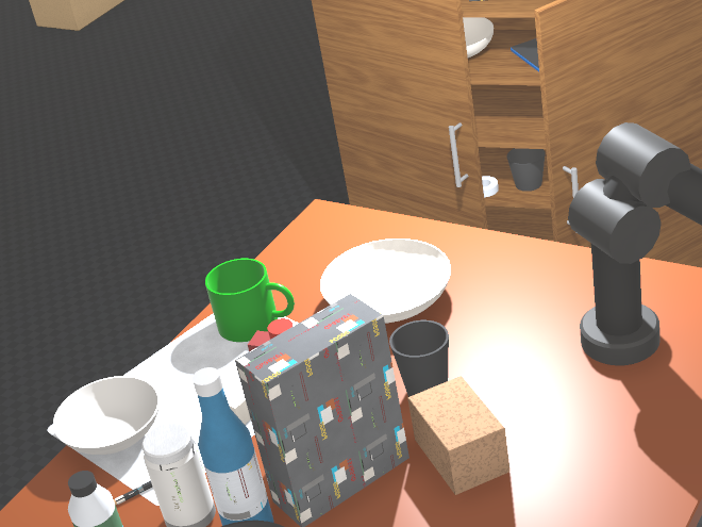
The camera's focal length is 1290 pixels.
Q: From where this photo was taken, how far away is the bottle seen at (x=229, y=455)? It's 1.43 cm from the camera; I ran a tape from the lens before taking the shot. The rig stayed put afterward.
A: I think there's been a mix-up: it looks like 1.43 m, not 1.43 cm.
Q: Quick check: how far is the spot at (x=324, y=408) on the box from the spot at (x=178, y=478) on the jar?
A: 0.19 m.
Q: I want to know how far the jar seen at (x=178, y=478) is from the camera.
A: 1.48 m.
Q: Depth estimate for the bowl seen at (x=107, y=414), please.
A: 1.74 m.
